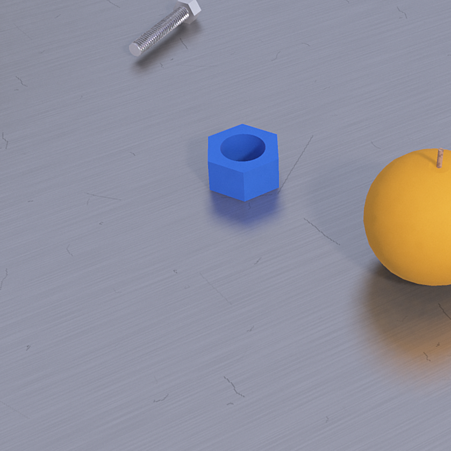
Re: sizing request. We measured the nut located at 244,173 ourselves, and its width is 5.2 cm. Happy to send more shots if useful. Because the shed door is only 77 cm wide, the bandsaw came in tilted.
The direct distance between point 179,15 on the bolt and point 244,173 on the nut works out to 26 cm.
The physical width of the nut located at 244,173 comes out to 5.2 cm.
